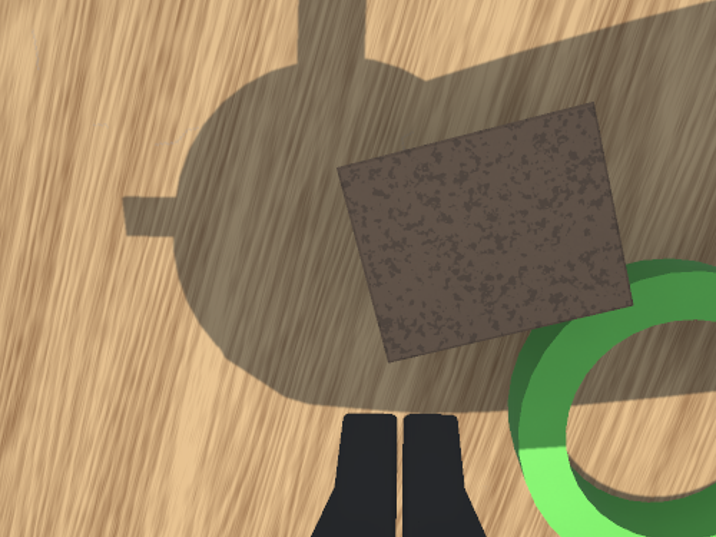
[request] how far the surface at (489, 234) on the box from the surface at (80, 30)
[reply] 153 mm
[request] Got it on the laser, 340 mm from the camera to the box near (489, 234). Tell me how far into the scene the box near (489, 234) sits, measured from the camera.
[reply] 340 mm
